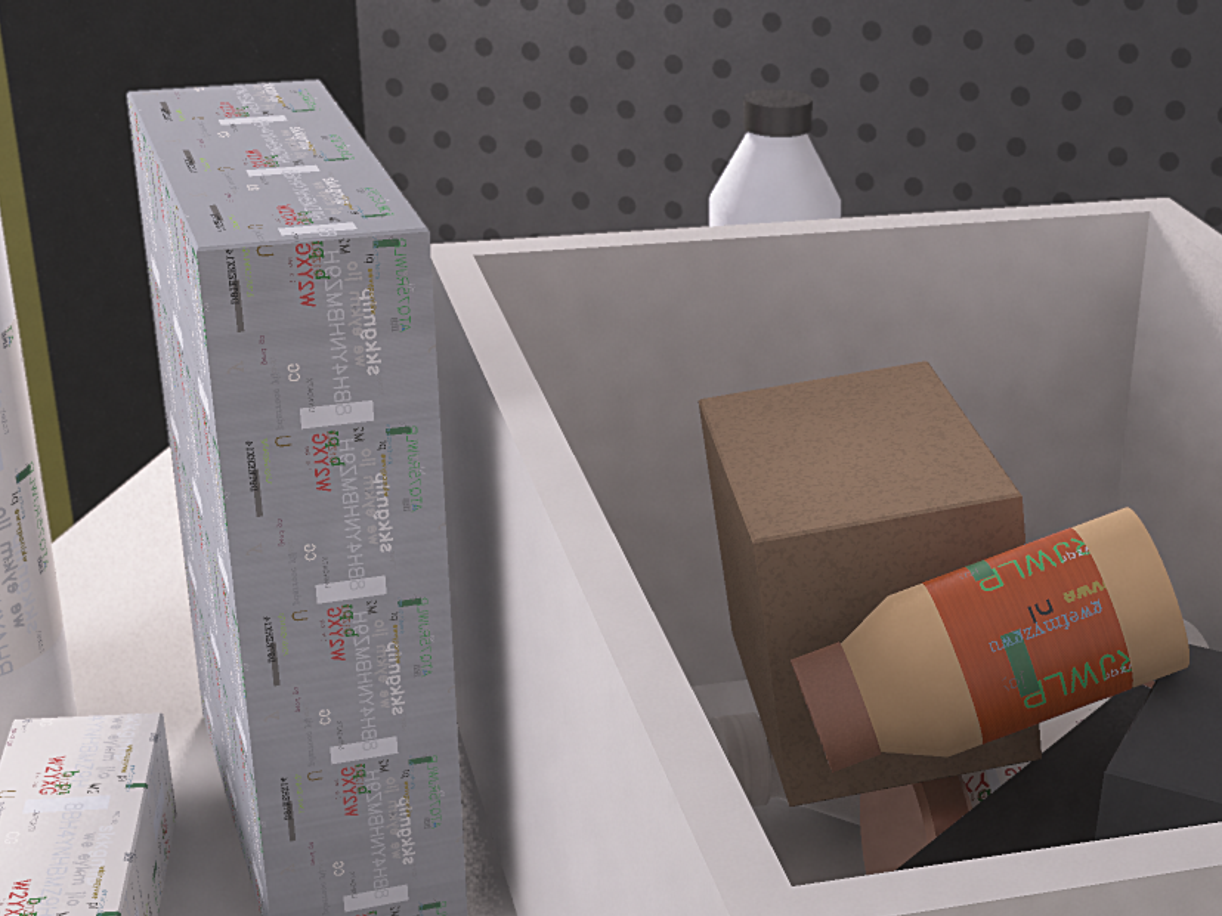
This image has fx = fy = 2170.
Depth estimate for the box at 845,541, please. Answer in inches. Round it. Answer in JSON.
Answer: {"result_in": 22}
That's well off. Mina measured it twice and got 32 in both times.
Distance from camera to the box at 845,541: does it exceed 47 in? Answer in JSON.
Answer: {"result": false}
